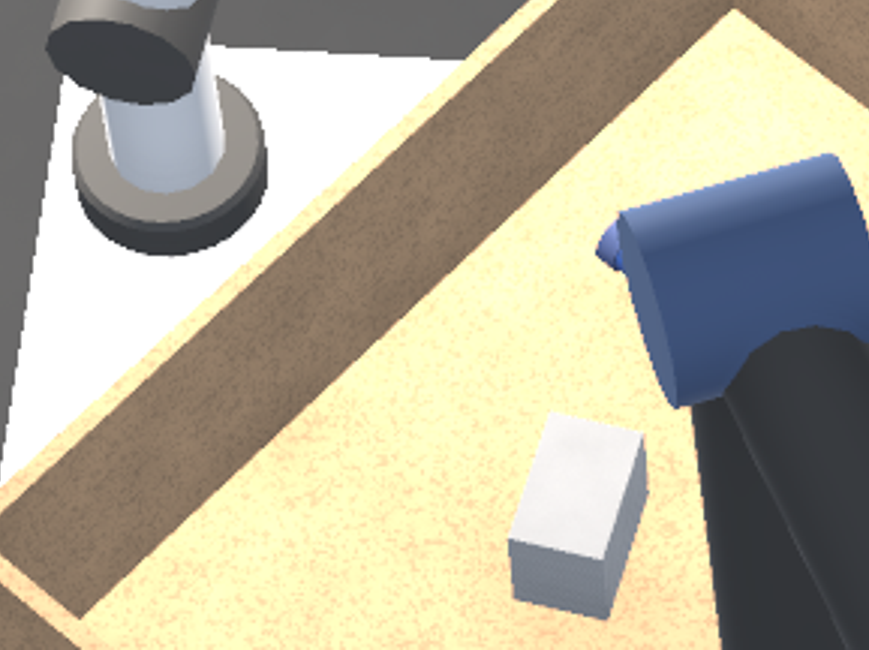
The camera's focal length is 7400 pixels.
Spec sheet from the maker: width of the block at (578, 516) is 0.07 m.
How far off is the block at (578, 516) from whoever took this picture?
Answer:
4.17 m
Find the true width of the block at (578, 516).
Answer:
0.07 m
